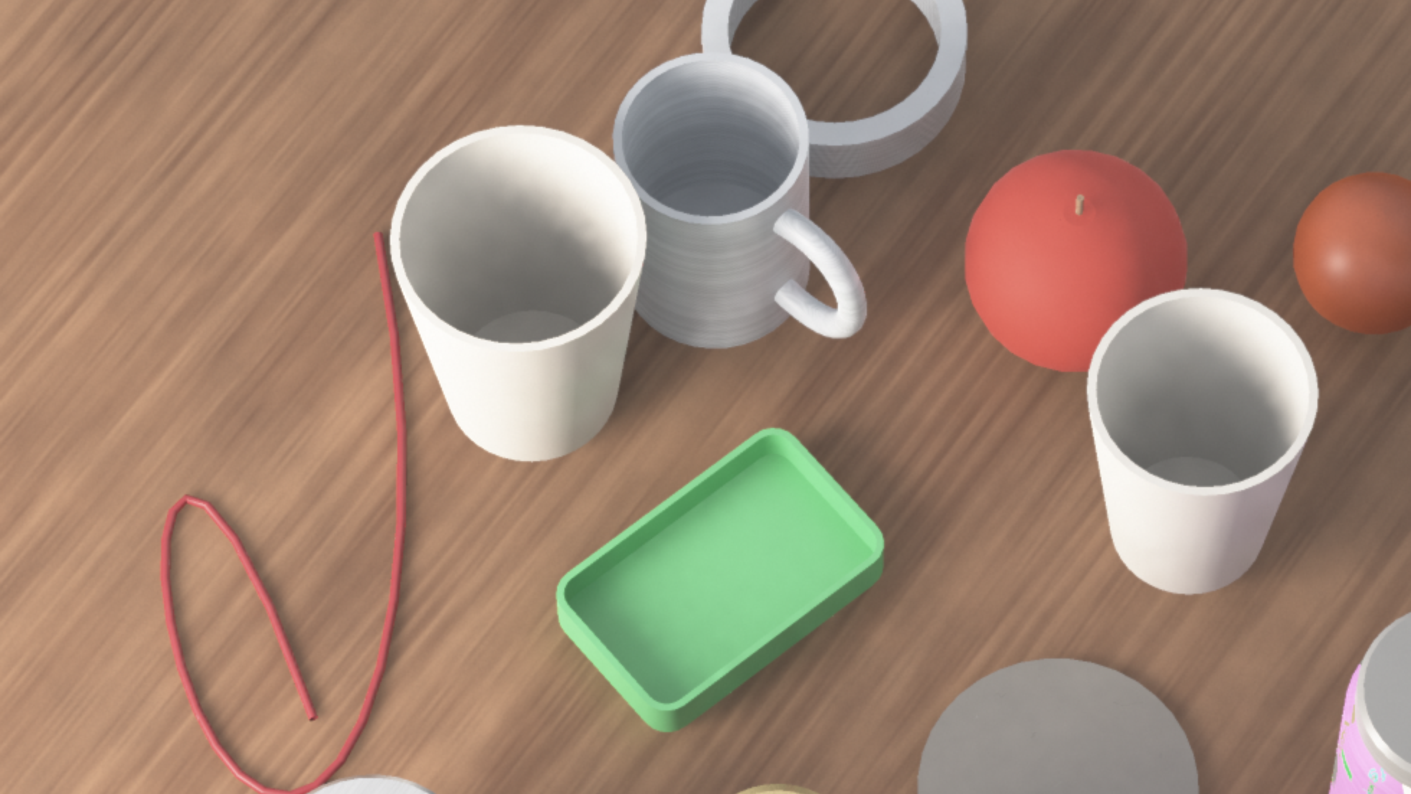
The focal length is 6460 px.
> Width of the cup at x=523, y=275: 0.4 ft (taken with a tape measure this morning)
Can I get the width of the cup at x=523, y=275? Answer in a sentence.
Measured across, the cup at x=523, y=275 comes to 0.4 ft.
